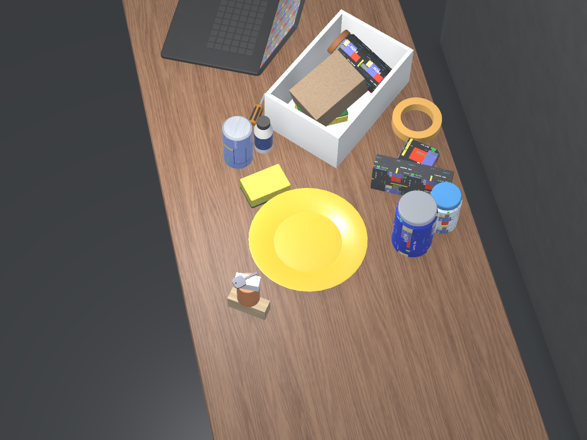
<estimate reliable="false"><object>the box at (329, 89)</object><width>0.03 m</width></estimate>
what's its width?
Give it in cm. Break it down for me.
Depth: about 292.5 cm
Endpoints: (303, 112), (354, 68)
Size in the image = sqrt((354 - 303)^2 + (112 - 68)^2) = 67 px
Focal length: about 1320 px
Physical size = depth * size in the image / focal length = 292.5 * 67 / 1320 = 14.8 cm
